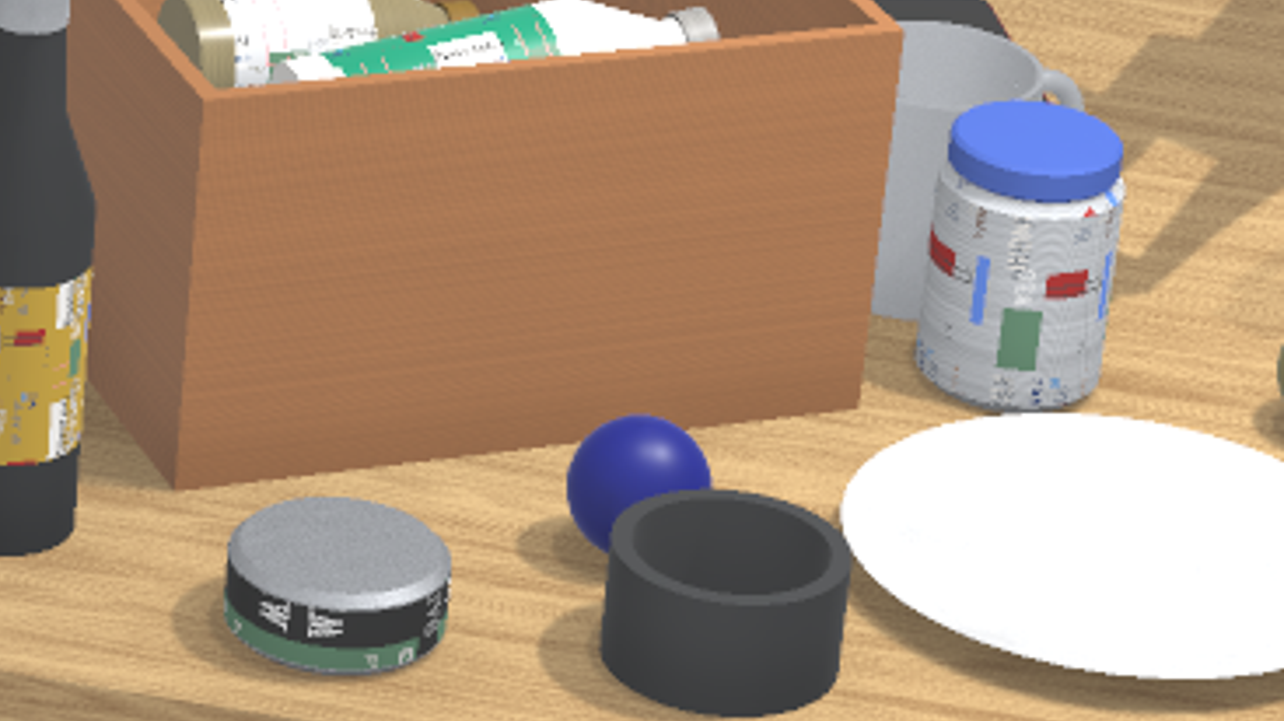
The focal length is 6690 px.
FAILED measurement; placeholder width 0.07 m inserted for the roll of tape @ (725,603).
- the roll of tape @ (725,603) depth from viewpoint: 2.48 m
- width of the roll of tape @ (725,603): 0.09 m
